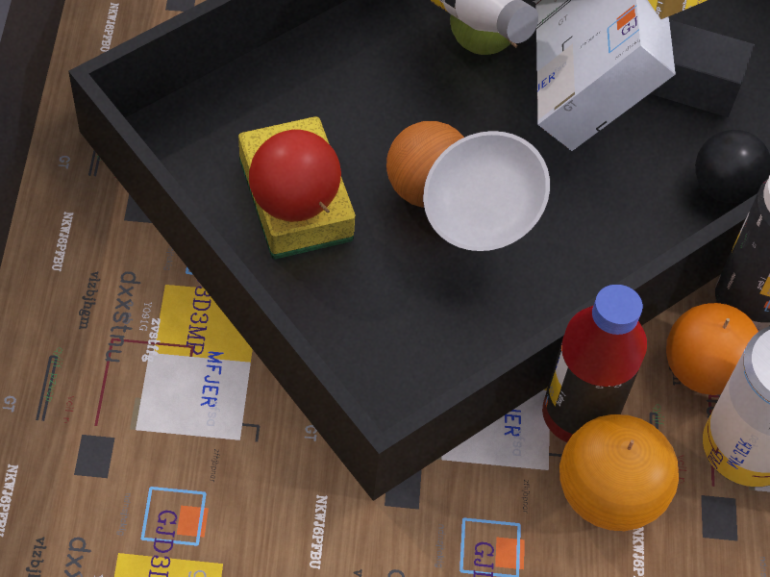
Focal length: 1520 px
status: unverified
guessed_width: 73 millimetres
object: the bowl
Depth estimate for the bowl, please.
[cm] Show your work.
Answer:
True size ≈ 9.3 cm
Endpoints: (424, 190), (549, 190)
Size in the image = 549 - 424 = 125 px
Depth = focal length · true size / size in the image = 1520 · 9.3 / 125 = 113.1 cm
